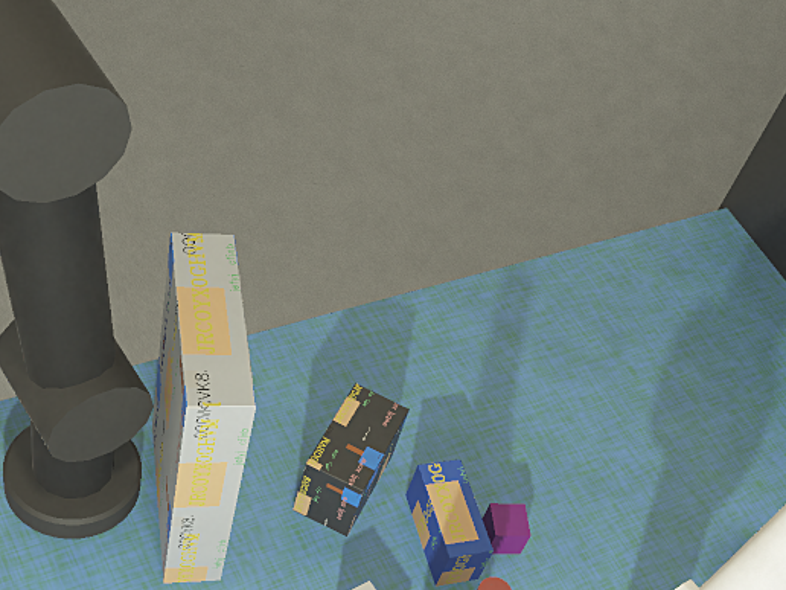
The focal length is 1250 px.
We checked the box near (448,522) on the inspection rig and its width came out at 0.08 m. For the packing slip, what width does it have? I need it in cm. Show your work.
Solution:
Physical size ≈ 8.0 cm (as stated)
There's nothing to calculate: the width is 8.0 cm.
